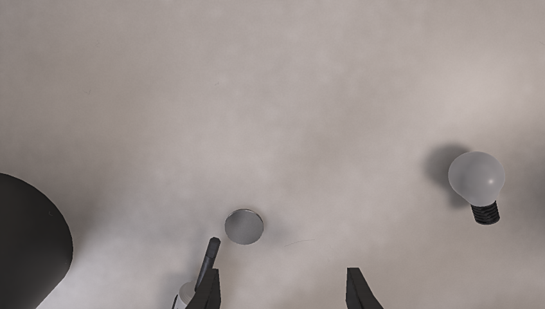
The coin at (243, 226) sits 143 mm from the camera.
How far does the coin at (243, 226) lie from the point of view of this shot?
The distance between the lens and the coin at (243, 226) is 143 mm.

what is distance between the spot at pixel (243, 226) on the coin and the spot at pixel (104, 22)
As the crow flies, the spot at pixel (243, 226) on the coin to the spot at pixel (104, 22) is 94 mm.

